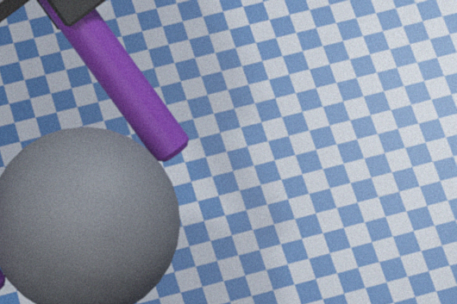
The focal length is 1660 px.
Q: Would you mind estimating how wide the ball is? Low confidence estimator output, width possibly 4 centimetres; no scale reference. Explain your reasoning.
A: Depth ≈ 48.2 cm
Opposite edges: (17, 154), (151, 288)
Apparent size = √((151 − 17)² + (288 − 154)²) = 190 px
True size = depth × apparent size / focal length = 48.2 × 190 / 1660 = 5.5 cm
